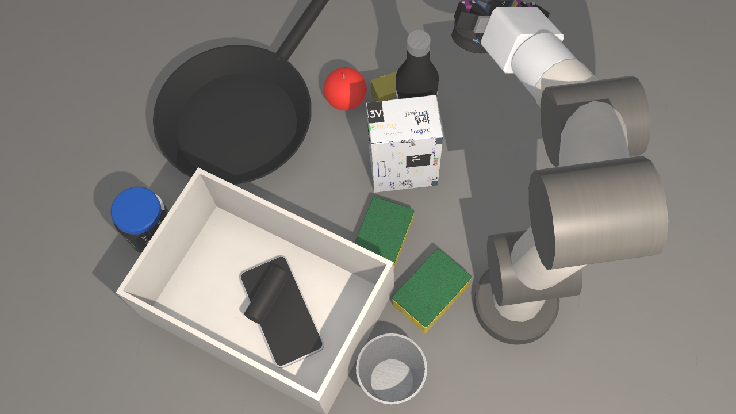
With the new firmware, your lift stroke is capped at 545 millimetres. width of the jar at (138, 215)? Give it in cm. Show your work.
Distance from the camera ≈ 115.6 cm
Opposite edges: (114, 201), (156, 229)
Size in pixels = √((156 - 114)² + (229 - 201)²) = 50 px
Focal length ≈ 840 px
True size = distance from the camera · size in pixels / focal length = 115.6 · 50 / 840 = 6.9 cm
